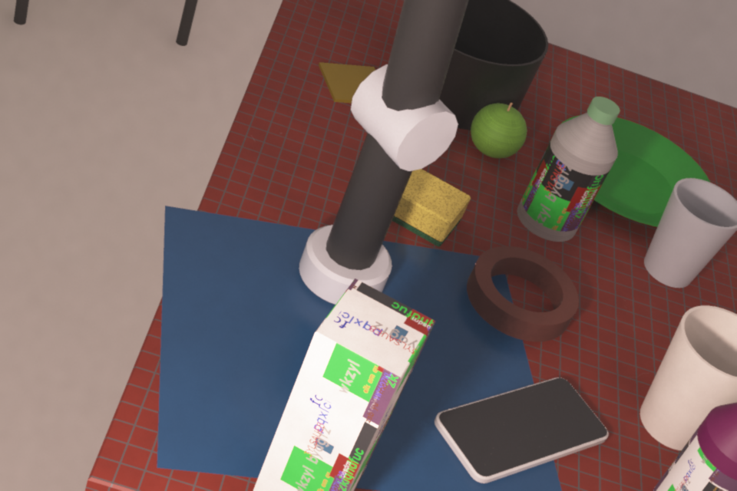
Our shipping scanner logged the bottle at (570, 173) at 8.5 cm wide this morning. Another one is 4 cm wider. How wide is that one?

That would be 12.5 cm.

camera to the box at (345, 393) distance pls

108.2 cm.

